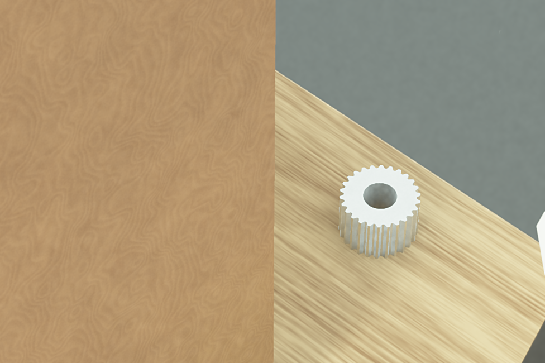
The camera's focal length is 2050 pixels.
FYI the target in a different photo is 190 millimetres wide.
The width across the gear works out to 33 millimetres.
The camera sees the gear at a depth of 848 millimetres.
